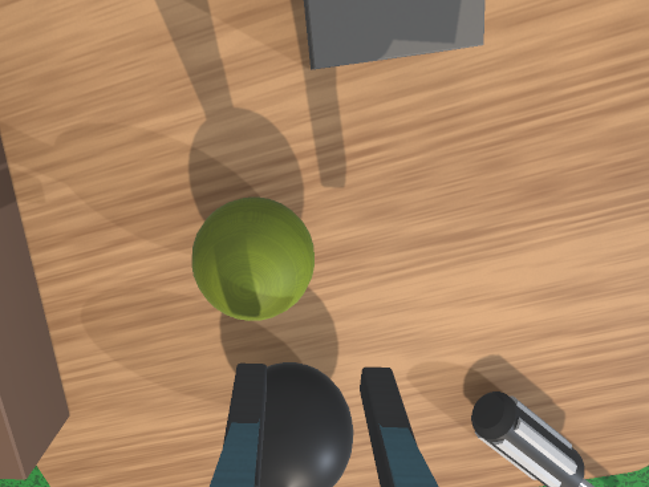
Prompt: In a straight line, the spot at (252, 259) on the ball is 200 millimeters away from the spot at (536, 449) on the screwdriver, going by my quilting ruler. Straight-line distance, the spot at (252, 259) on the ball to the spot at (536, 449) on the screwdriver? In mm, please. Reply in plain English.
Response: It's 200 millimeters.

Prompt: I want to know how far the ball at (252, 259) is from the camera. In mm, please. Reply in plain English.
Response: The camera is 164 millimeters from the ball at (252, 259).

